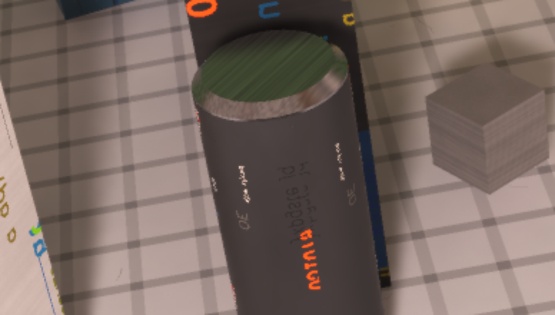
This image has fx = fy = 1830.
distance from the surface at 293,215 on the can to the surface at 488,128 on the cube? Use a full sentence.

Measured in 3D, the distance from the surface at 293,215 on the can to the surface at 488,128 on the cube is 155 mm.

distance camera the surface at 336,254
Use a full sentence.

The camera is separated from the surface at 336,254 by 631 mm.

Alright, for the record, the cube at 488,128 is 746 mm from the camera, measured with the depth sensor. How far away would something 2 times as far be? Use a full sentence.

It works out to 1492 mm.

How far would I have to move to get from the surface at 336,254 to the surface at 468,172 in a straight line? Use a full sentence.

The segment joining the surface at 336,254 and the surface at 468,172 has a length of 151 mm.

